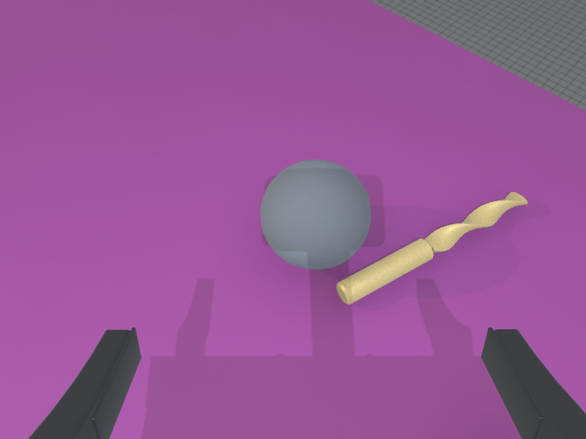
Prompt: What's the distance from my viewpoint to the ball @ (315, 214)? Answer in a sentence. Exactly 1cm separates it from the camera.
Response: About 21.1cm, going by the photo. Is 1cm a typo?

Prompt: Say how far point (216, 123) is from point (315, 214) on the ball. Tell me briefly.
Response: About 13.5cm.

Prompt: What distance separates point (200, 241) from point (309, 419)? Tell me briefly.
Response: ~11.2cm

